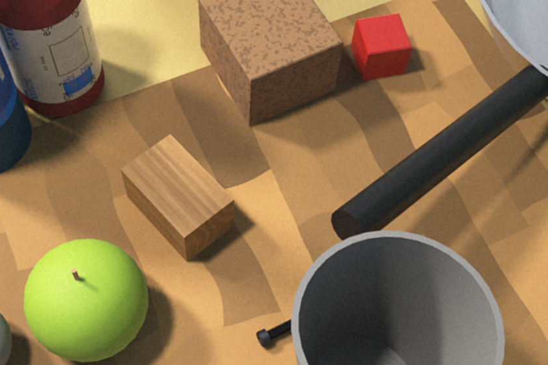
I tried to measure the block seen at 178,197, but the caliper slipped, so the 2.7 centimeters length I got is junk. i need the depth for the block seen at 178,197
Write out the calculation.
Physical span ~ 6.4 cm
Opposite edges: (141, 155), (217, 238)
Span in pixels = sqrt((217 - 141)**2 + (238 - 155)**2) = 113 px
Focal length ~ 800 px
Distance from the camera = focal length * physical span / span in pixels = 800 * 6.4 / 113 = 45.3 cm
